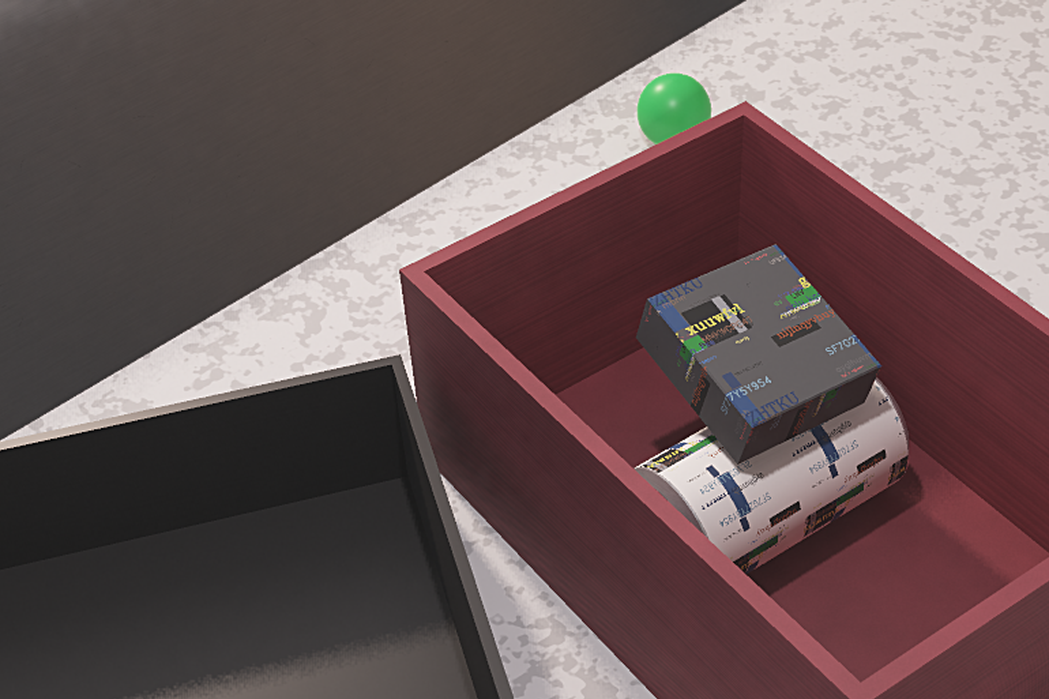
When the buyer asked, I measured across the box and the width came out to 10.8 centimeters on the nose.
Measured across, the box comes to 10.8 centimeters.
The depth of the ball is 142.3 centimeters.
